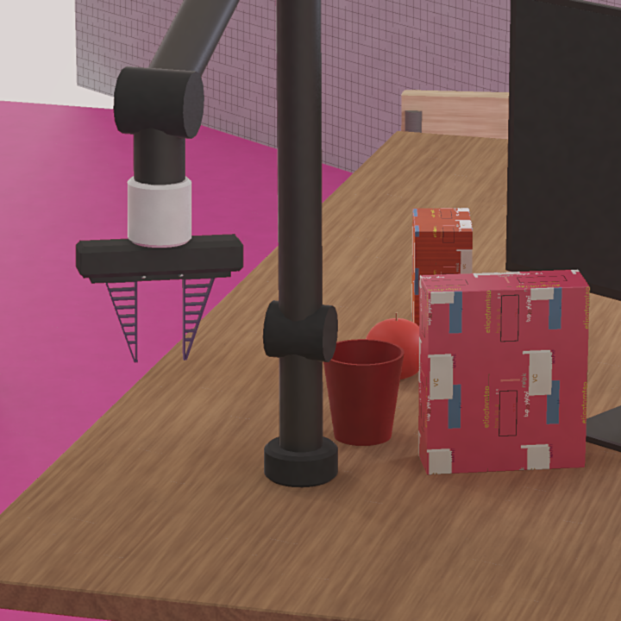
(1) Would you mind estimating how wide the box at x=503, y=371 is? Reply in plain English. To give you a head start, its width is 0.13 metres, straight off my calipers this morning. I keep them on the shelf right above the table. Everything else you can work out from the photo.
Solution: Edge to edge, the box at x=503, y=371 spans 0.13 metres.
